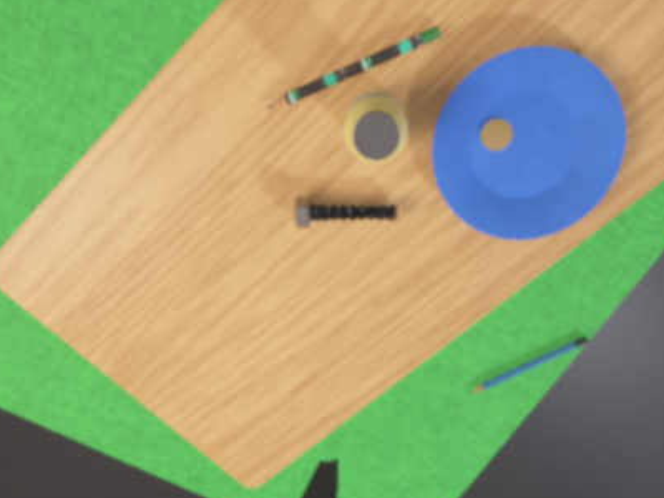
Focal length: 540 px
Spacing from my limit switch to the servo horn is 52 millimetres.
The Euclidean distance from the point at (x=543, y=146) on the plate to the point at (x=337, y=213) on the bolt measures 176 millimetres.
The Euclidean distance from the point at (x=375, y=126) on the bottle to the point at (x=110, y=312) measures 320 millimetres.
